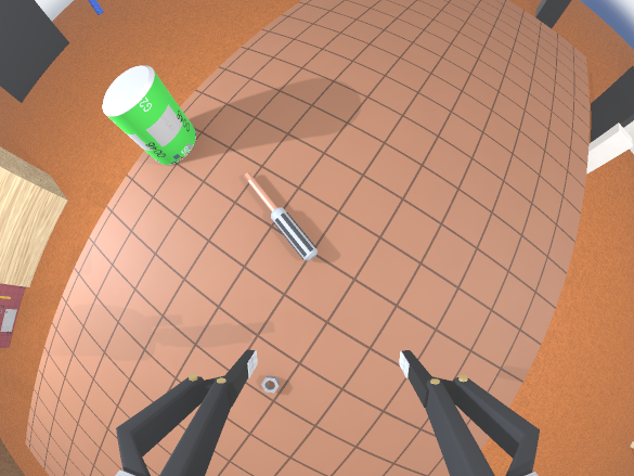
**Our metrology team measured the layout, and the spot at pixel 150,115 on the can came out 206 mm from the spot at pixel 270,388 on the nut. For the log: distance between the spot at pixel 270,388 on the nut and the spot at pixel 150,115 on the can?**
206 mm

